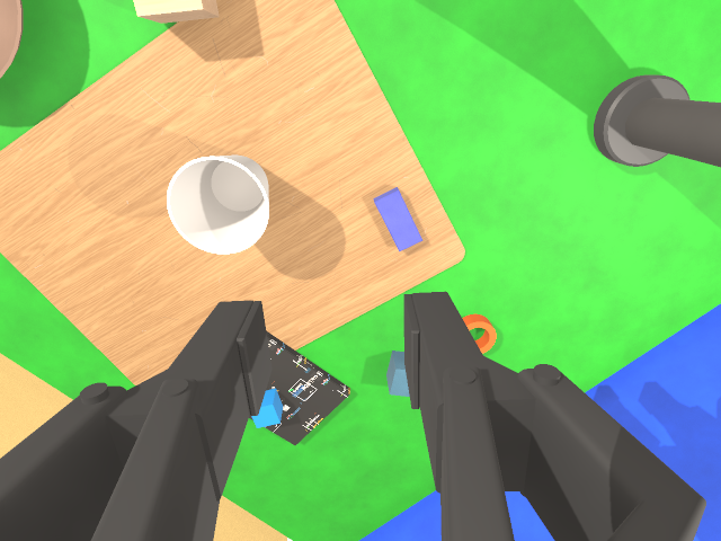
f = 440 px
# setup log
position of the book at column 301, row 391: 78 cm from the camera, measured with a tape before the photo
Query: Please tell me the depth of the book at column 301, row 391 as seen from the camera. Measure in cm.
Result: 78 centimetres
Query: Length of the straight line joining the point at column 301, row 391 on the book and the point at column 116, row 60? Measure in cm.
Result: 57 centimetres
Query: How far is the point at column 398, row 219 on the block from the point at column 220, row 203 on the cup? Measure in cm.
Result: 26.2 centimetres
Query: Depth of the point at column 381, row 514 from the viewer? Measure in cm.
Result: 94.5 centimetres
